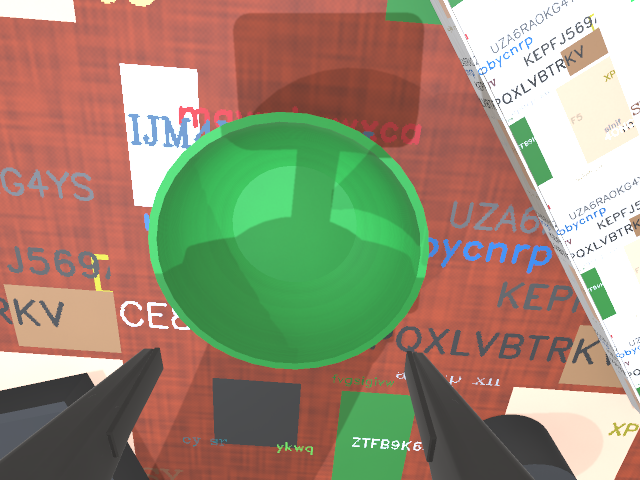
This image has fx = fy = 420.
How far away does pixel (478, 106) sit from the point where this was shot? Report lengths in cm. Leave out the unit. 16.1
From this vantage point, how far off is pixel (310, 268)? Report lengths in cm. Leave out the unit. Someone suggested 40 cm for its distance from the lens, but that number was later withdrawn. 18.5
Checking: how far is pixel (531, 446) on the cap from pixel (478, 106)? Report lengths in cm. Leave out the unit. 16.2
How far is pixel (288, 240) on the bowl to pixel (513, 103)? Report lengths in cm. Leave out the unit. 10.1
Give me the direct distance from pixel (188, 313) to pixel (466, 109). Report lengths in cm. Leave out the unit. 13.4
